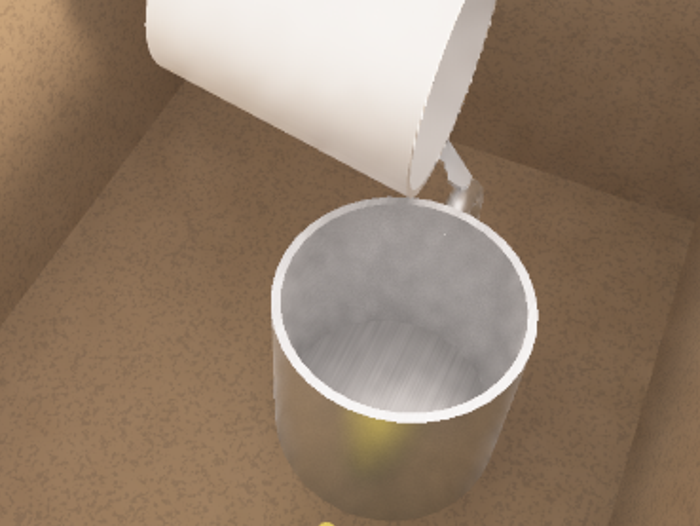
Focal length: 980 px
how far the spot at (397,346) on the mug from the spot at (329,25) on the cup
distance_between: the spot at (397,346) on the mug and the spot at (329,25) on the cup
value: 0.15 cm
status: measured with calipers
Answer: That 0.15 cm doesn't fit this picture. I'd estimate 0.15 m.
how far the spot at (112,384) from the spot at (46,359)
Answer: 0.03 m
